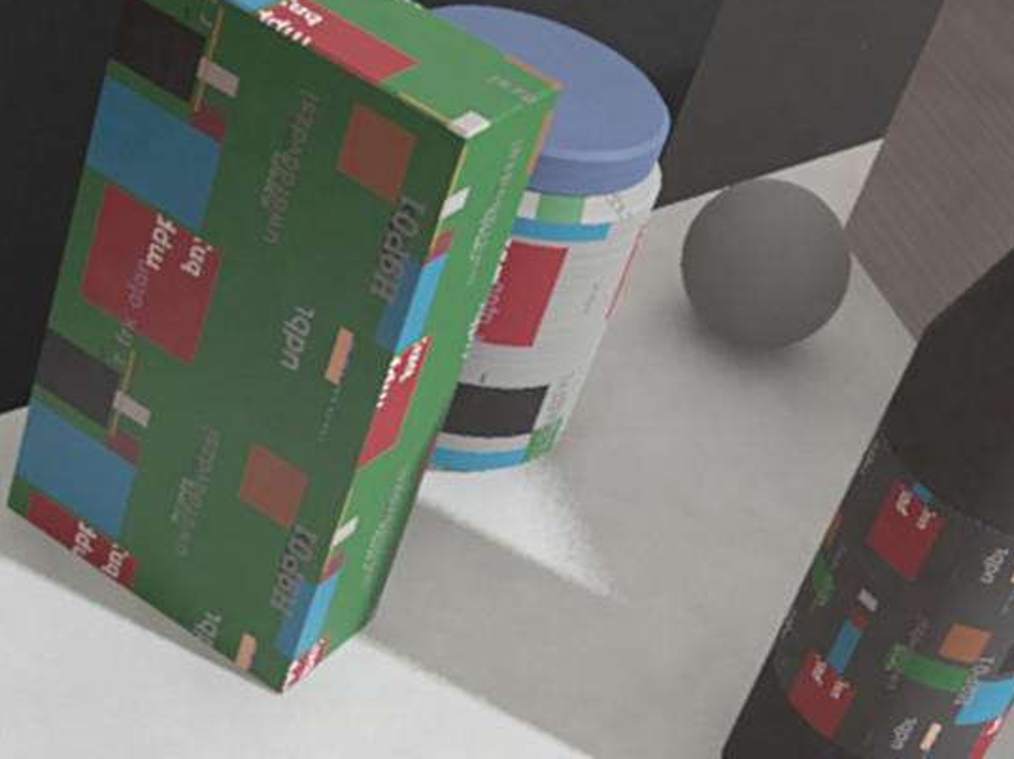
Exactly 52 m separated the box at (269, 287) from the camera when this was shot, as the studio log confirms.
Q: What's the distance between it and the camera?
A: Roughly 52.1 cm. The 52 m figure must have the wrong number or unit.
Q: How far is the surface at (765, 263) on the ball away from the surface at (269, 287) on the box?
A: 25.5 cm
